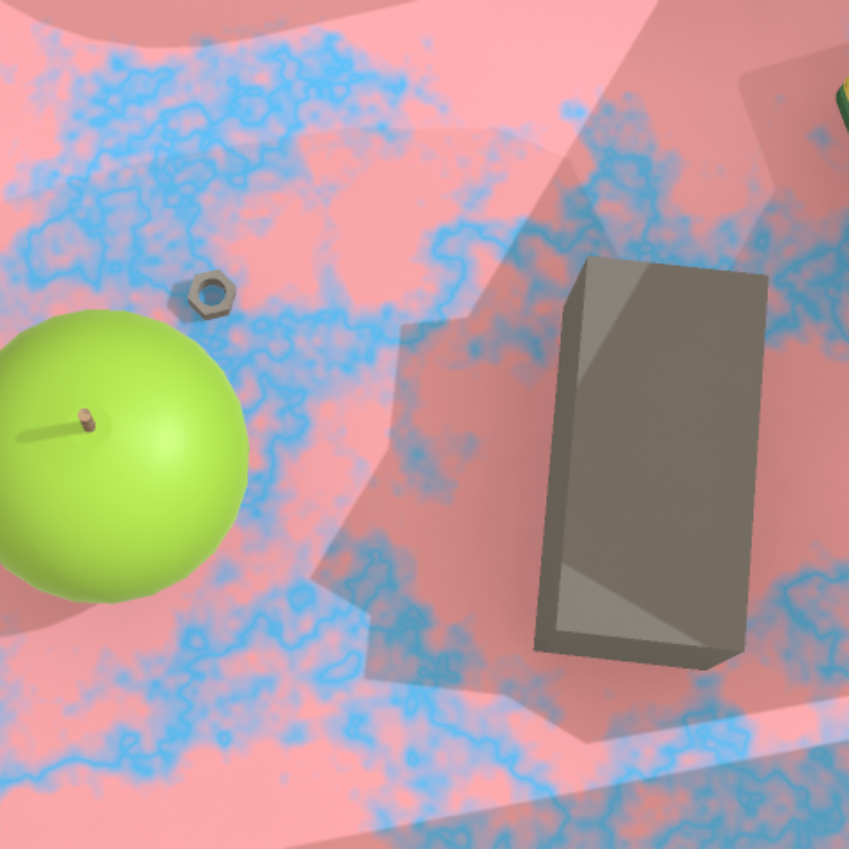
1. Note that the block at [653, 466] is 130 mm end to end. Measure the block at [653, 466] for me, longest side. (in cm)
13 cm
